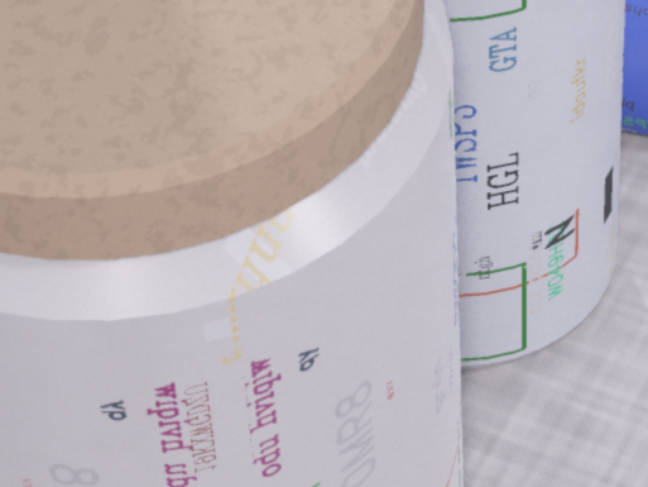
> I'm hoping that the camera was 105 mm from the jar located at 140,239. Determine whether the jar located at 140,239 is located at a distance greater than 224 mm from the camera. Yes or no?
Yes
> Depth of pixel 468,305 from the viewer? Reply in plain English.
Pixel 468,305 sits about 476 mm away.
